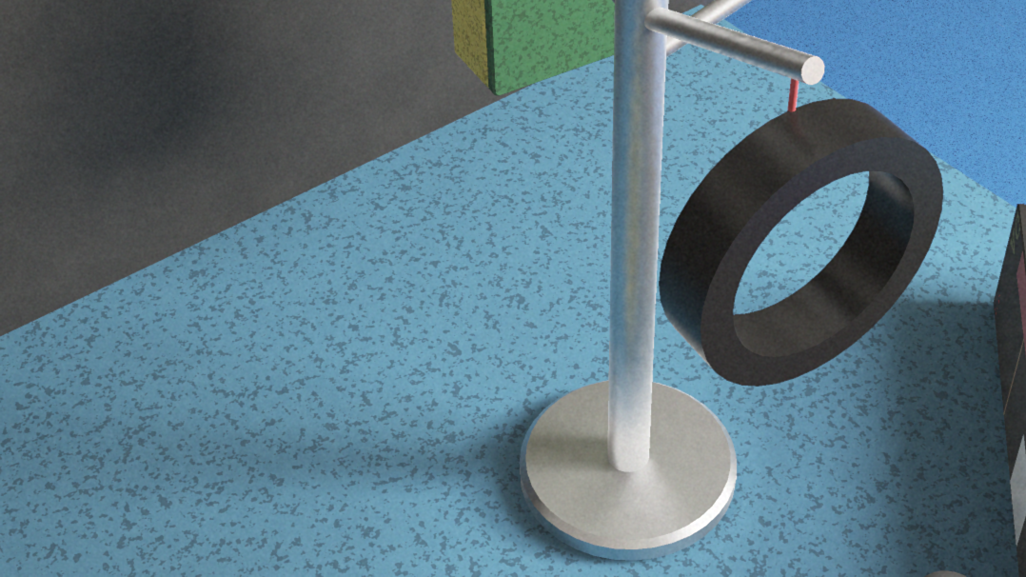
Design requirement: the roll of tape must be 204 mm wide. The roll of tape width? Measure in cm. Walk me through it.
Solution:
Depth ≈ 49.9 cm
Edge pixels: (693, 346), (906, 133)
Span in pixels = √((906 − 693)² + (346 − 133)²) = 301 px
Focal length ≈ 1550 px
Real span = depth × span in pixels / focal length = 49.9 × 301 / 1550 = 9.7 cm
